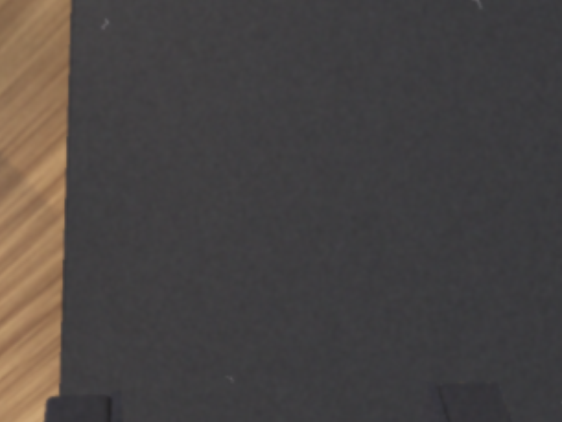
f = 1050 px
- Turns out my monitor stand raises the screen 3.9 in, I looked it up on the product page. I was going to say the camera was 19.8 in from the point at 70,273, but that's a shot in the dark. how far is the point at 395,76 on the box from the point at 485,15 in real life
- Looks like 0.8 in.
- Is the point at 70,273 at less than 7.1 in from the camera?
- No
